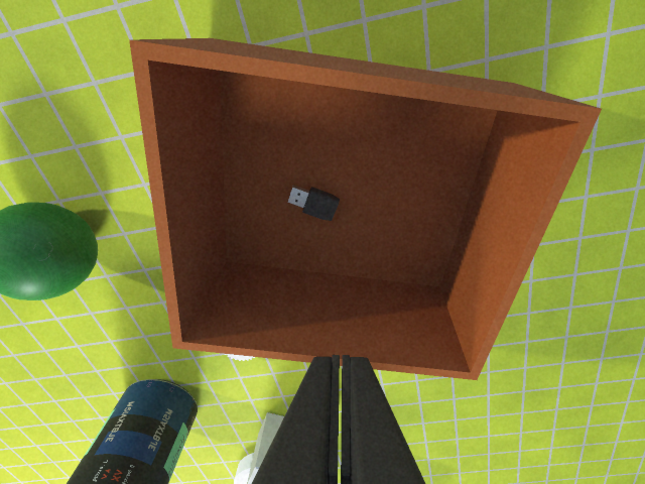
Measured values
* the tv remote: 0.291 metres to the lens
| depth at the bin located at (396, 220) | 0.263 metres |
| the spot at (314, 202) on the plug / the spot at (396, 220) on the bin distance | 0.062 metres |
